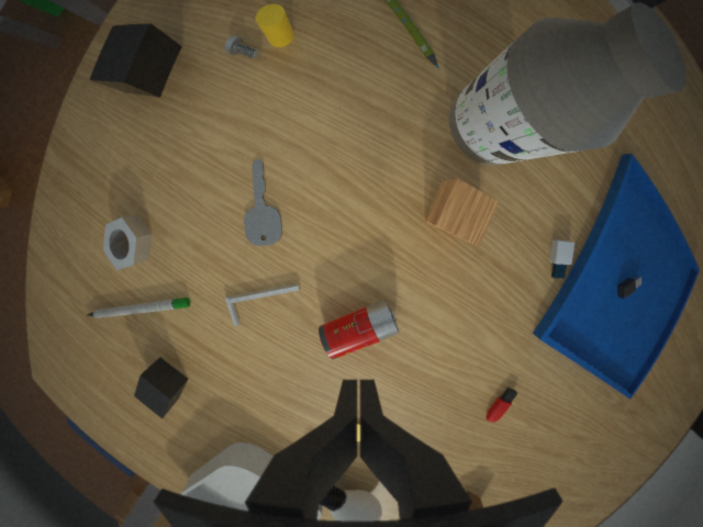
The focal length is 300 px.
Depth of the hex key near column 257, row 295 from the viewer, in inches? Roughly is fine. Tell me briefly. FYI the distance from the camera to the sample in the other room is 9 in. 8 in, roughly.
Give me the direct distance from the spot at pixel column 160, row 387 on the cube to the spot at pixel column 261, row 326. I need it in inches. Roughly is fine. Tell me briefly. About 4 in apart.
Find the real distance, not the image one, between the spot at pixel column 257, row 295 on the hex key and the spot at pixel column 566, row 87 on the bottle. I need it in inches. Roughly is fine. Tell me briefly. The distance is about 8 in.
